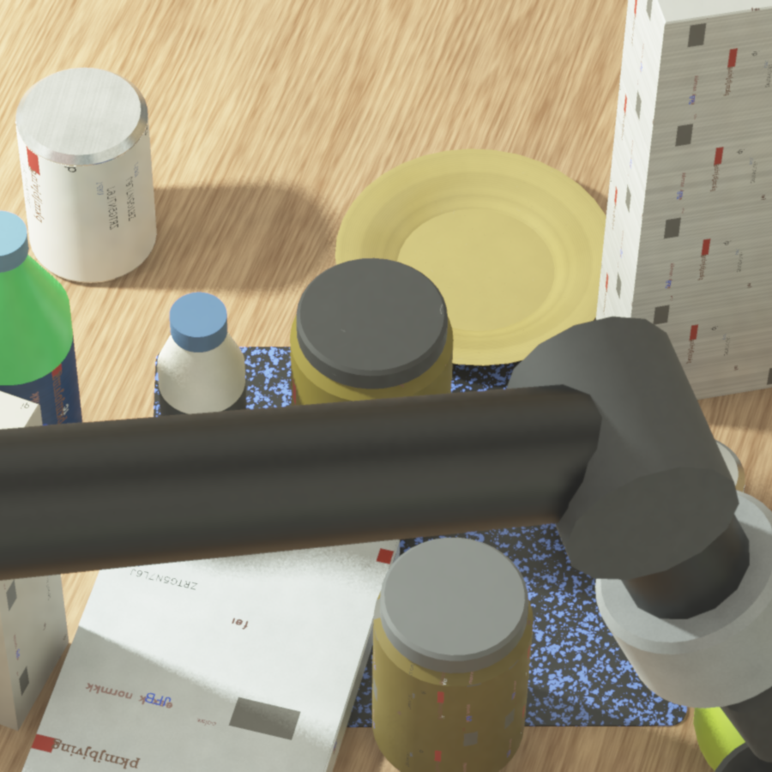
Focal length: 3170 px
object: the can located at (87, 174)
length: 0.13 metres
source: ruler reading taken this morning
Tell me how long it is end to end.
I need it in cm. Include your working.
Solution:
Physical size = 13.0 cm (as stated)
No estimate is needed, so the answer is 13.0 cm.
